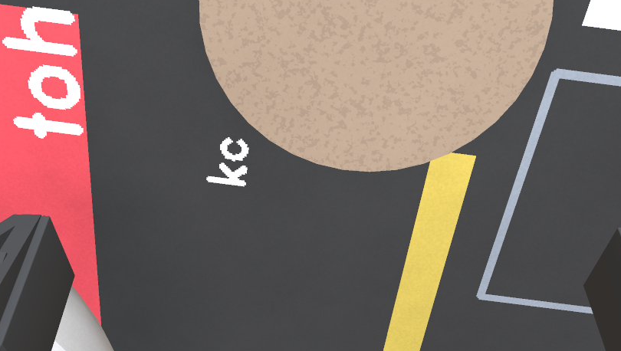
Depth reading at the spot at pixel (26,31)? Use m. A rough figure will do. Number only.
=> 0.17
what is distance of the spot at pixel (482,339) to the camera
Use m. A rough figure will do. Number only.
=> 0.21
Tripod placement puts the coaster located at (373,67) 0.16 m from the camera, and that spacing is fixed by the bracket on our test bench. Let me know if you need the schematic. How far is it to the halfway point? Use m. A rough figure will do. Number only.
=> 0.08
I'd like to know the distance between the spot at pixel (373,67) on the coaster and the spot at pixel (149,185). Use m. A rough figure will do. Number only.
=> 0.07
